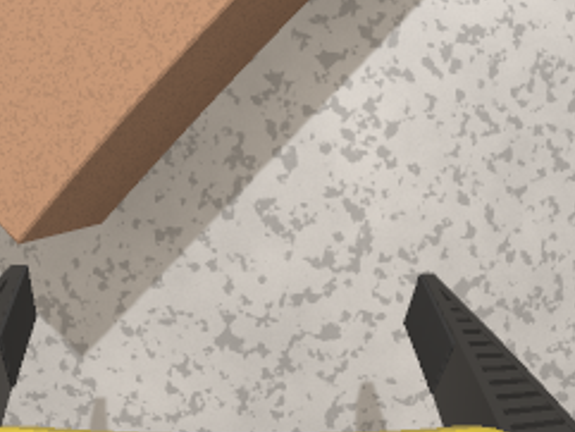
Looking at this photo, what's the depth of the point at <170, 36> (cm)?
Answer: About 13.7cm
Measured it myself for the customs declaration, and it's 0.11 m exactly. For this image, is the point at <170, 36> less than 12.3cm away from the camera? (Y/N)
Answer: Y
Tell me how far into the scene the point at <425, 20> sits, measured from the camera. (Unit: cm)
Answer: About 16.6cm
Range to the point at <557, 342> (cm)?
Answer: About 17.2cm
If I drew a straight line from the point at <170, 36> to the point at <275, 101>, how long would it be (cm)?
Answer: About 6.2cm
